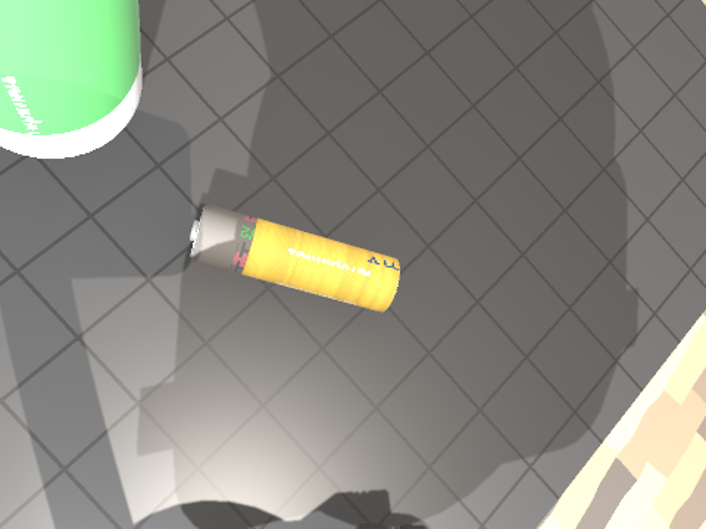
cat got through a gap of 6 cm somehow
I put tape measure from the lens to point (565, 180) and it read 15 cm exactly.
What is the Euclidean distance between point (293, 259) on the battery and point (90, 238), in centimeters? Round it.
4
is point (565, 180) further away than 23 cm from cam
No
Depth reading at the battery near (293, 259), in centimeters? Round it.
12
